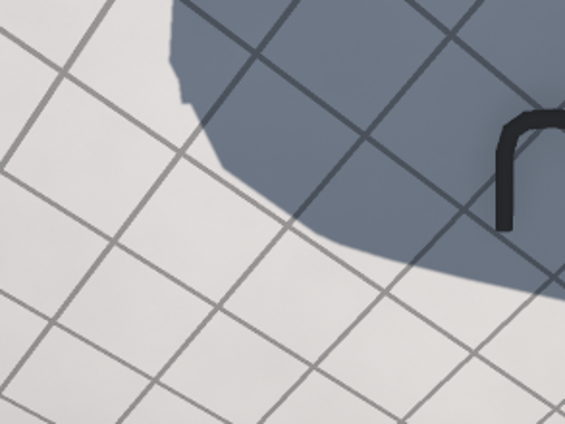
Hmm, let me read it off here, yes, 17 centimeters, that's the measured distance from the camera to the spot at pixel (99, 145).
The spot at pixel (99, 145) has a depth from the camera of 17 centimeters.
